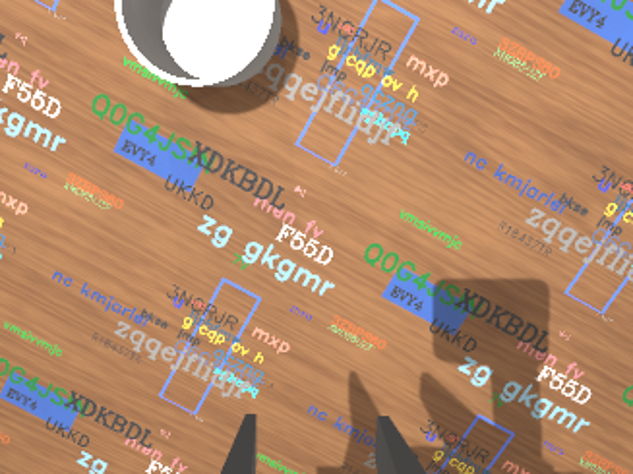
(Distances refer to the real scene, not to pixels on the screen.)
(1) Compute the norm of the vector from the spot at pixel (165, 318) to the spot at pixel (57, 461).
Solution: My estimate is 14.8 cm.
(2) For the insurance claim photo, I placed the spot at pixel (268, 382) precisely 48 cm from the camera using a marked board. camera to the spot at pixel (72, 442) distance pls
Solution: 48.7 cm from the camera.
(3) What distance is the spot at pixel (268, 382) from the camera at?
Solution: I'll go with the given 48 cm.
